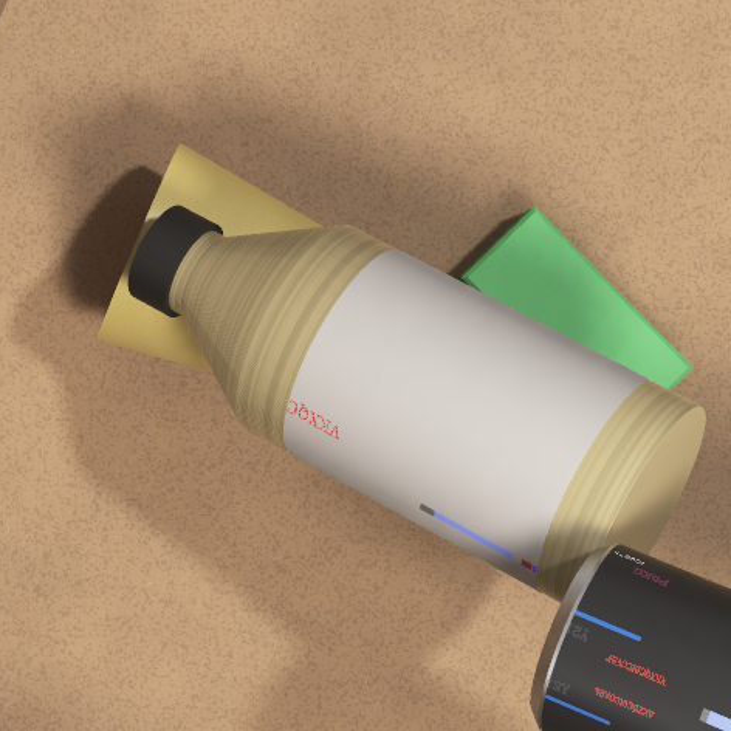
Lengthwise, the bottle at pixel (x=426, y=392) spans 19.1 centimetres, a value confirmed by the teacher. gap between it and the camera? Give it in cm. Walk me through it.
Actual span ≈ 19.1 cm (as stated)
Edge pixels: (140, 245), (665, 523)
Span in the image = √((665 - 140)² + (523 - 245)²) = 594 px
Focal length ≈ 3170 px
Distance from the camera = focal length · actual span / span in the image = 3170 · 19.1 / 594 = 101.9 cm
